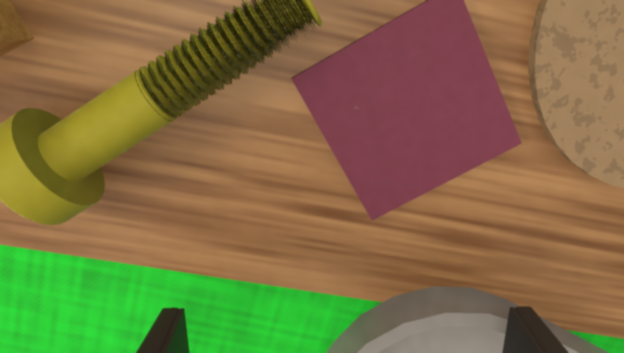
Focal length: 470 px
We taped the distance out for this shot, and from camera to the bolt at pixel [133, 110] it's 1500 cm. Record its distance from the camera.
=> I think there's been a mix-up: it looks like 11.5 cm, not 1500 cm.
